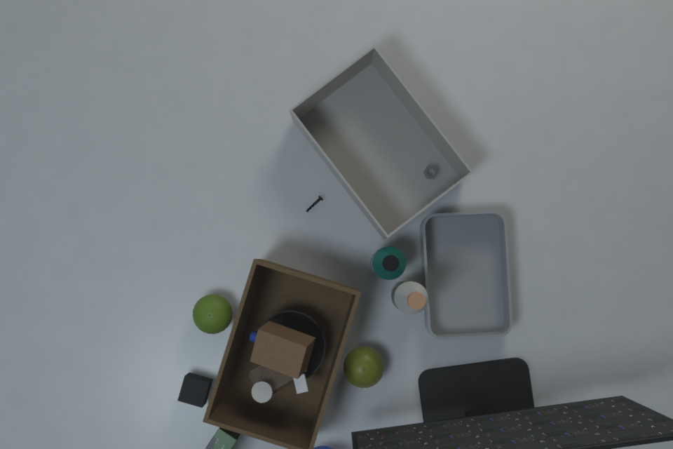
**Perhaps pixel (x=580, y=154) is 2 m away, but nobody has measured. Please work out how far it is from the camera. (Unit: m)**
1.59 m

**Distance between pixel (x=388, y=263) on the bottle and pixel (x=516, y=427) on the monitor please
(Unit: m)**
0.36 m

